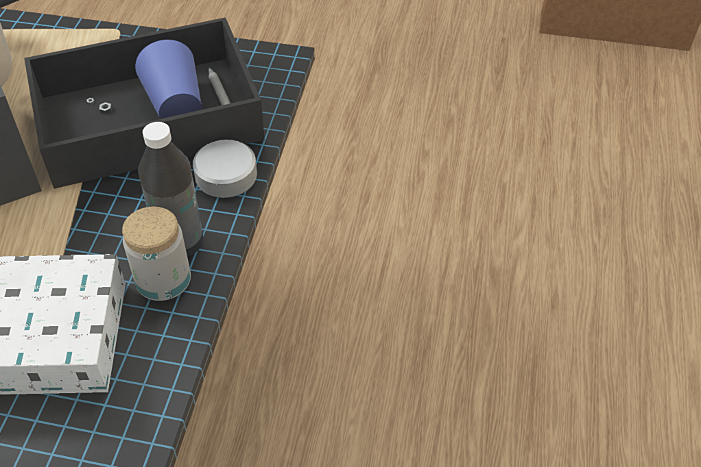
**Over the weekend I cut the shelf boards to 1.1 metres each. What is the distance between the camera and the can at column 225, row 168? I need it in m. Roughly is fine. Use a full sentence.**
Seen from the camera, the can at column 225, row 168 lies at a depth of 1.15 metres.

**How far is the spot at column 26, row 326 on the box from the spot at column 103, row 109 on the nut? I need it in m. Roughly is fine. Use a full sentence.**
The vector from the spot at column 26, row 326 on the box to the spot at column 103, row 109 on the nut has a length of 0.42 metres.

